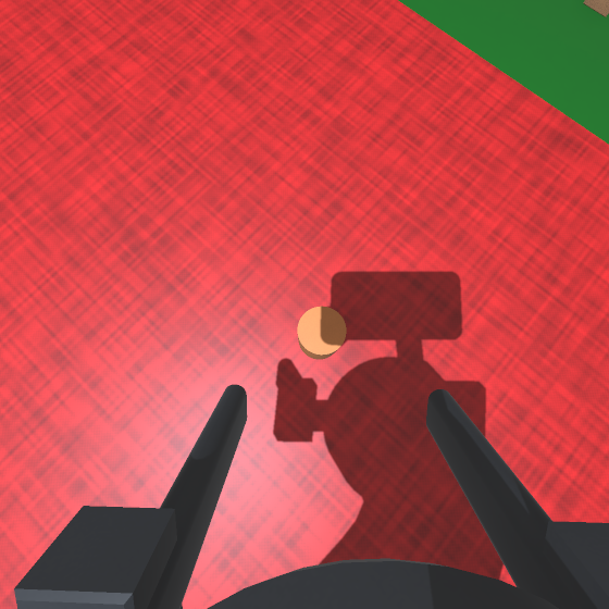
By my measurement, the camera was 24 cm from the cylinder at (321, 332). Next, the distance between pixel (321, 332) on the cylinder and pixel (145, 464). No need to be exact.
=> about 16 cm
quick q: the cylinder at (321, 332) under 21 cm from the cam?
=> no
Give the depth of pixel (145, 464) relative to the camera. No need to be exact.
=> about 26 cm
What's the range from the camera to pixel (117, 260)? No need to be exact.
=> about 30 cm
